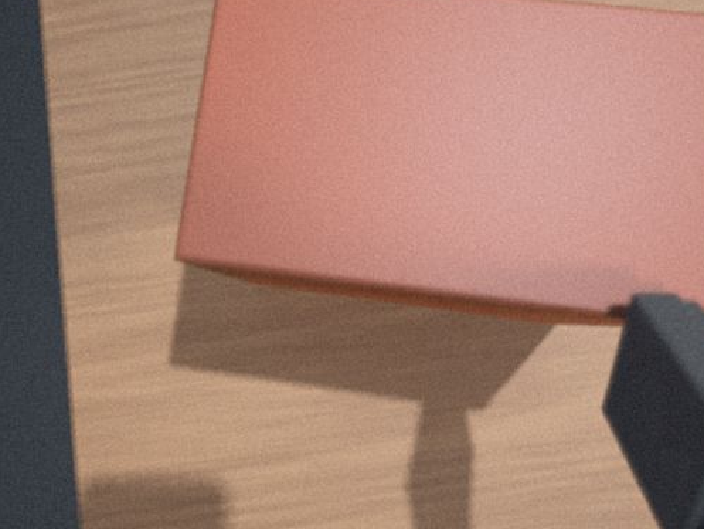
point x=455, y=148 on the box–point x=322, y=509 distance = 11 centimeters
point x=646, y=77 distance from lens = 10 centimeters
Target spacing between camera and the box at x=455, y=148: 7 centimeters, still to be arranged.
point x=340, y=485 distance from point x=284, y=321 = 4 centimeters
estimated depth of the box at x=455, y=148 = 10 centimeters
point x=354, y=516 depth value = 17 centimeters
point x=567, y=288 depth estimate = 10 centimeters
